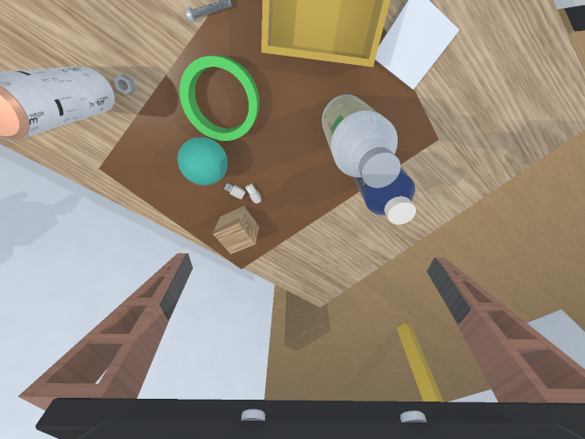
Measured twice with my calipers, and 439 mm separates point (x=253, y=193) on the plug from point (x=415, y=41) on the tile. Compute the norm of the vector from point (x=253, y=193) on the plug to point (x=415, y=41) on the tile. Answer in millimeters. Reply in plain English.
I get 439 mm.
